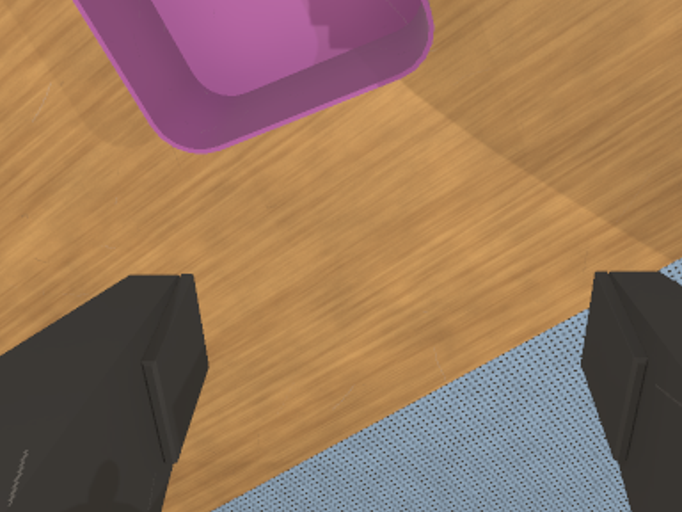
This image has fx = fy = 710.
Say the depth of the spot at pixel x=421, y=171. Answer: 17 inches.
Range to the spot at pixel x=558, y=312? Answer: 19.1 inches.
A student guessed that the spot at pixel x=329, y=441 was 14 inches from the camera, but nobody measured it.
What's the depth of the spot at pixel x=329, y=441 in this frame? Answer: 22.2 inches.
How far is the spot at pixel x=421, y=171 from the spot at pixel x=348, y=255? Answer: 3 inches.
